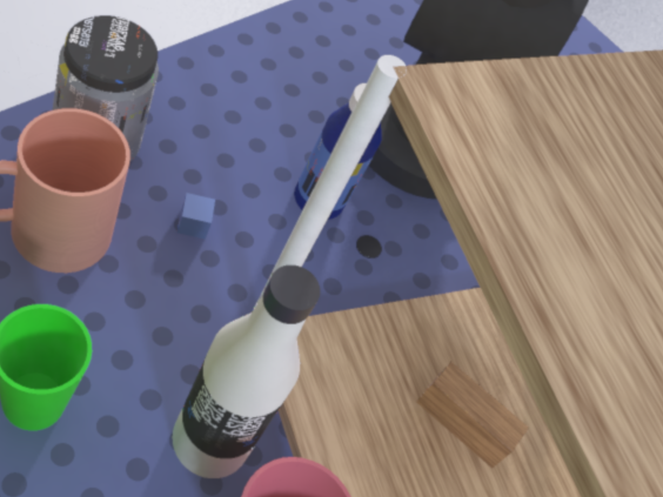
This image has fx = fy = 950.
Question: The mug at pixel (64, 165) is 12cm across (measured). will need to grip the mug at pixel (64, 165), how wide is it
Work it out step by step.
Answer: True size = 12.0 cm (from the question)
So the width is 12.0 cm.
